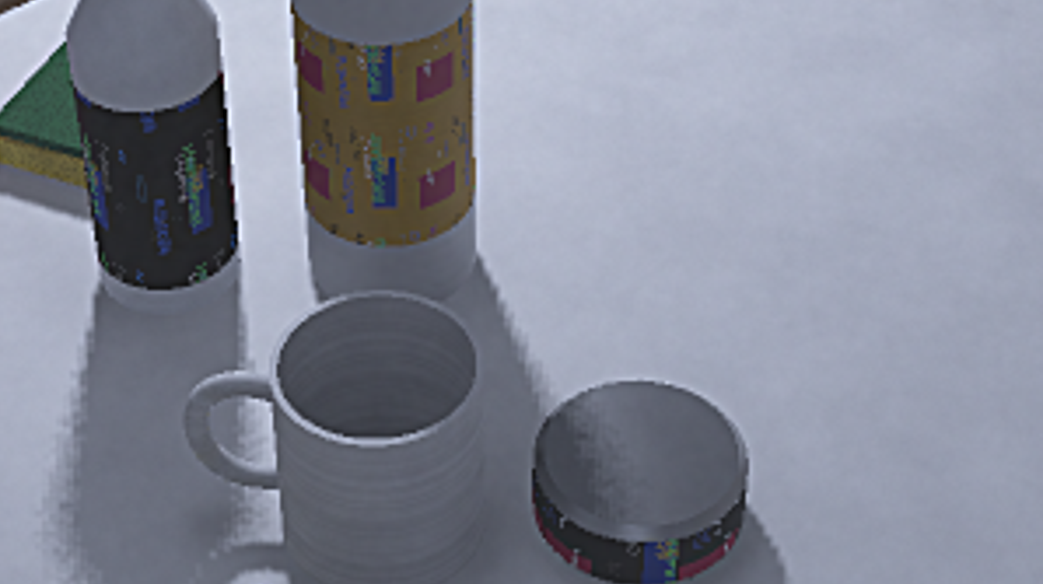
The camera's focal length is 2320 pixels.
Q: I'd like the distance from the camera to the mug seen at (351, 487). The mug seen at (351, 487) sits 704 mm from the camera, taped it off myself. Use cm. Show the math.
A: Depth: about 70.4 cm (your figure)
There's nothing to calculate: the depth is 70.4 cm.
